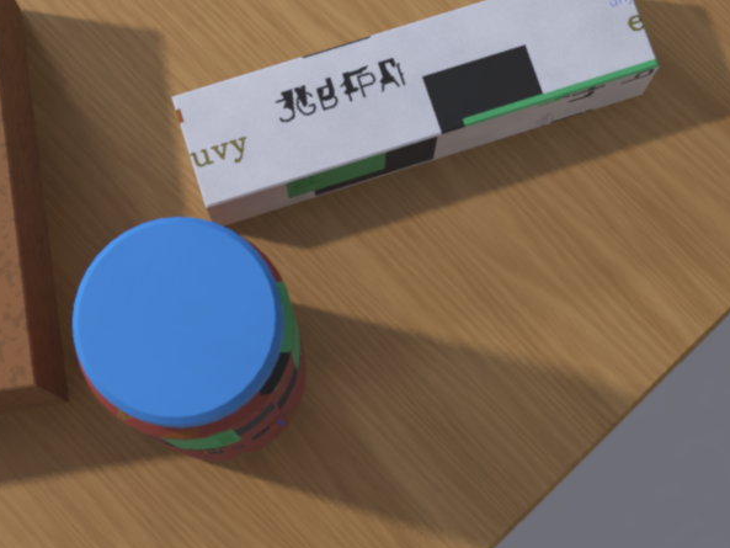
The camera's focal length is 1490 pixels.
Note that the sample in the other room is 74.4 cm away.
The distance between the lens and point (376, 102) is 55.8 cm.
